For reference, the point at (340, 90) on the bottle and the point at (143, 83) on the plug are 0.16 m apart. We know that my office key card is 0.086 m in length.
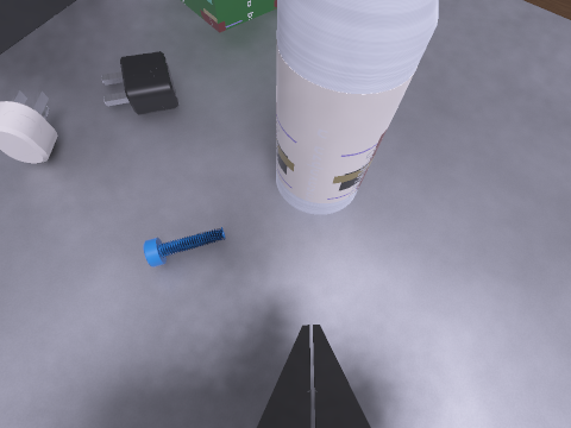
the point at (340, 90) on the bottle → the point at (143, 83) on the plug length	0.16 m.
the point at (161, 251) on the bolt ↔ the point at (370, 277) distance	0.118 m.
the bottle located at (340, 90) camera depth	0.101 m.
